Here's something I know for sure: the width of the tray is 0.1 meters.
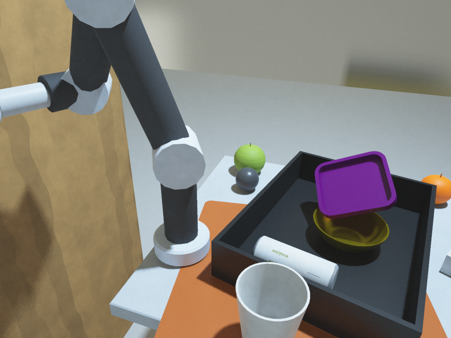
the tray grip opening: 0.1 meters
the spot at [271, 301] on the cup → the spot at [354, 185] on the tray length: 0.22 meters
